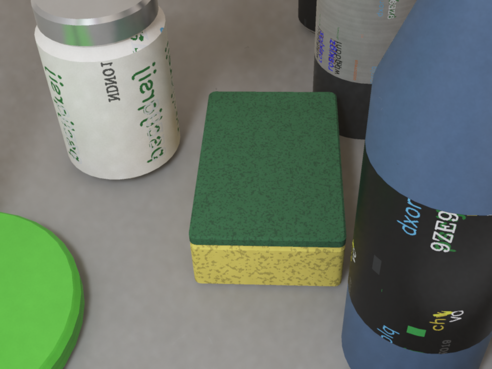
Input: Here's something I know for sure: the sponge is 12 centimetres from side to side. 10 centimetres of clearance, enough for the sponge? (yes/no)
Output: No
